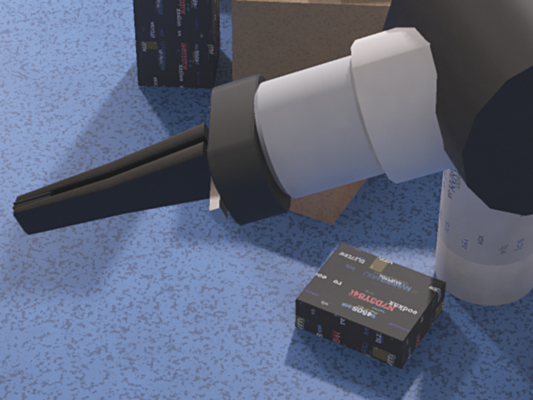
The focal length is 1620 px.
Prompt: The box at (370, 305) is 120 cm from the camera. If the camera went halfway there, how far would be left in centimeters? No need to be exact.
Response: That comes to 60 cm.

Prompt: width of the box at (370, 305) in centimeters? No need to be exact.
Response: 10 cm wide.

